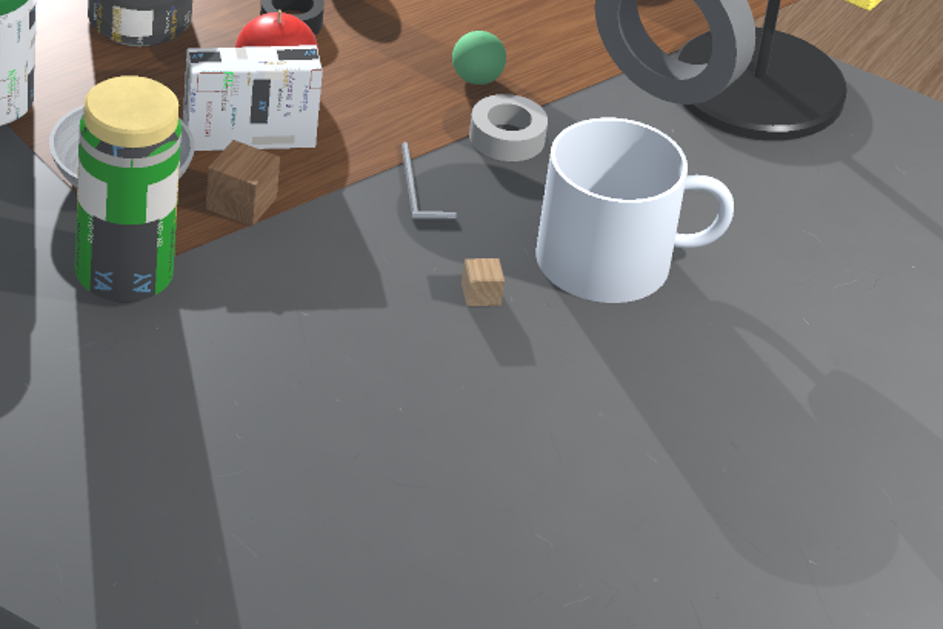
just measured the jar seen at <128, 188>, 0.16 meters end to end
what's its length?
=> 0.16 meters.
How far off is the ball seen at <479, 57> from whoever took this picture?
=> 2.37 meters.
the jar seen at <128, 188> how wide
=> 0.07 meters.
